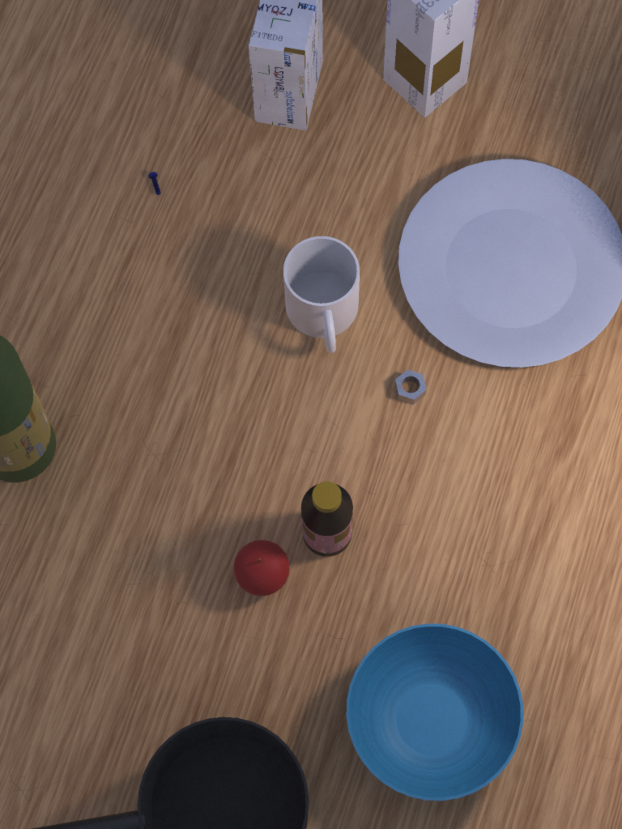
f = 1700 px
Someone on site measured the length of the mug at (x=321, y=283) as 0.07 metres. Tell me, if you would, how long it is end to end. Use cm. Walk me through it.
Actual size = 7.0 cm (given)
There's nothing to calculate: the length is 7.0 cm.
